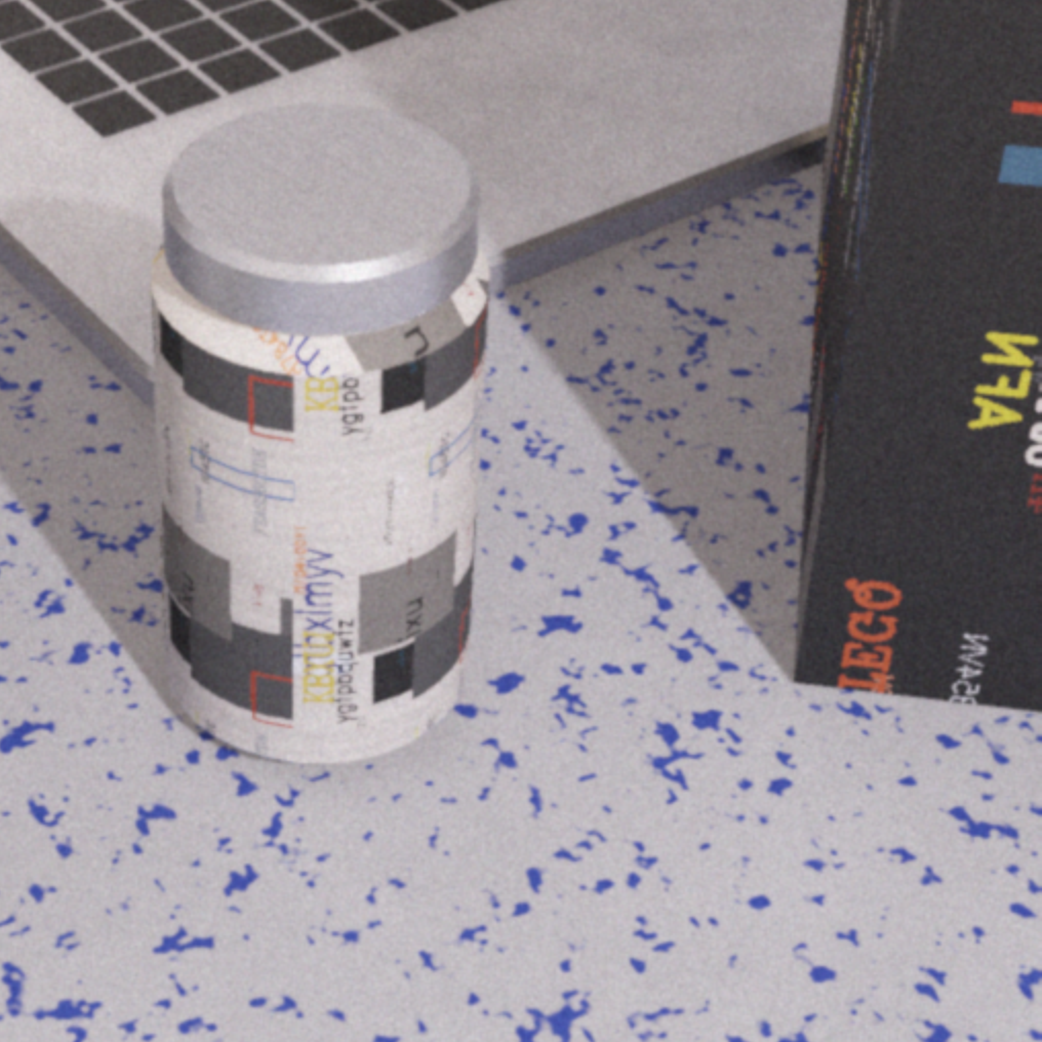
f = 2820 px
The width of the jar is 6 cm.
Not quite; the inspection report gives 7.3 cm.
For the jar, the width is 7.3 cm.
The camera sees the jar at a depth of 60.7 cm.
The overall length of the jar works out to 15.5 cm.
